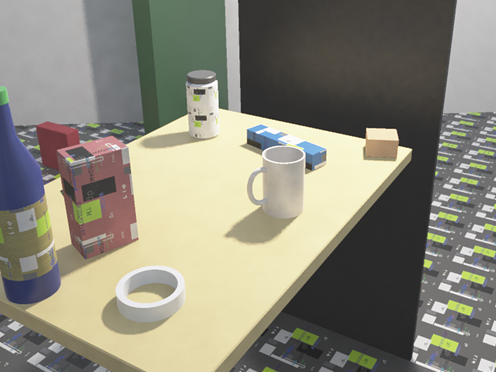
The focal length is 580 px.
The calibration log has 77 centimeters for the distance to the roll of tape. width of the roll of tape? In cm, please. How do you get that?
Distance = 77.0 cm (from the question)
Opposite edges: (116, 298), (184, 289)
Size in pixels = √((184 − 116)² + (298 − 289)²) = 69 px
Actual size = distance × size in pixels ÷ focal length = 77.0 × 69 ÷ 580 = 9.2 cm
